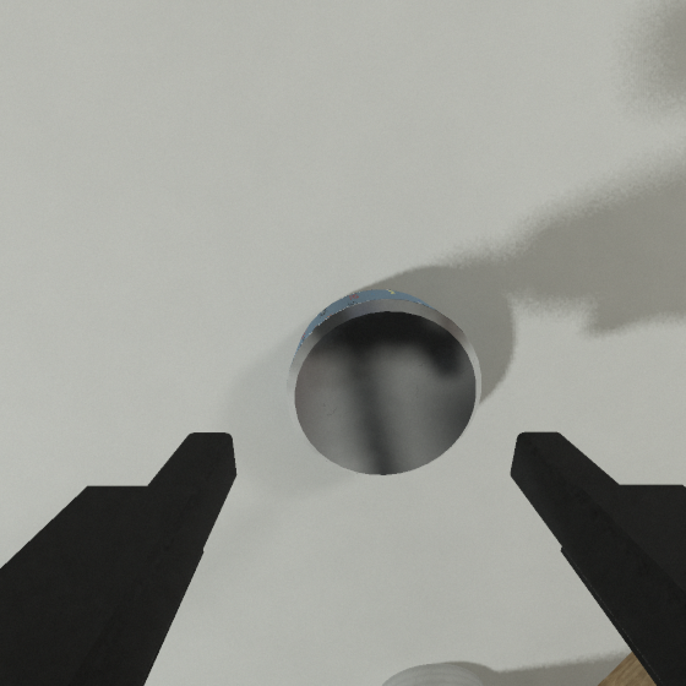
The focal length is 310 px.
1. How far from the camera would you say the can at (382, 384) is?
approx. 13.1 cm
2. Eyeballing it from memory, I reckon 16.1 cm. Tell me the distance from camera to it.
approx. 13.1 cm
